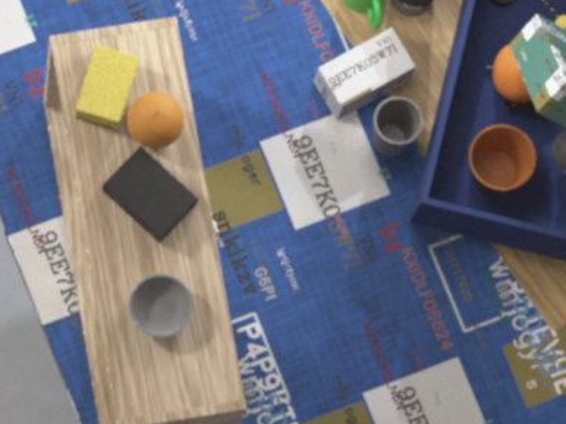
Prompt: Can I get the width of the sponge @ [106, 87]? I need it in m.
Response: 0.06

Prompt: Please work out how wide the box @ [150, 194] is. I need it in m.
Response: 0.1

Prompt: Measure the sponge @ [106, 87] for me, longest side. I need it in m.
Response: 0.09

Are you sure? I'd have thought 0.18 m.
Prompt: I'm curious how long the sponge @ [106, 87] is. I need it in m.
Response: 0.09

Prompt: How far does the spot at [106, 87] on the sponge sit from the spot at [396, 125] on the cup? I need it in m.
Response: 0.55

